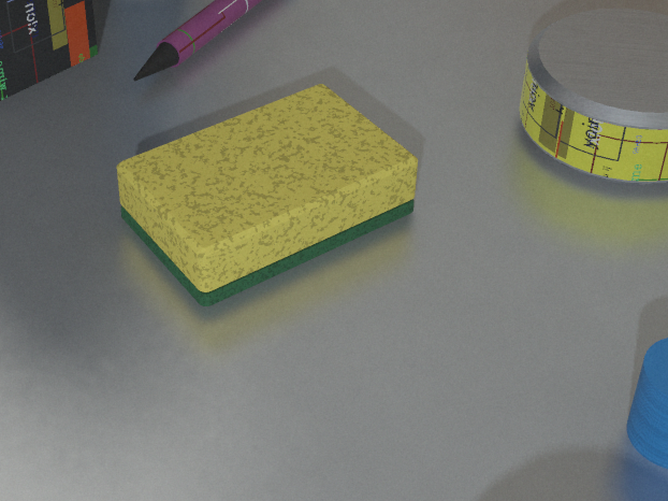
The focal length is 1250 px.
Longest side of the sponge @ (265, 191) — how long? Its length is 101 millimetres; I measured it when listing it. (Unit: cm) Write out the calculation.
Actual size = 10.1 cm (from the question)
There's nothing to calculate: the length is 10.1 cm.
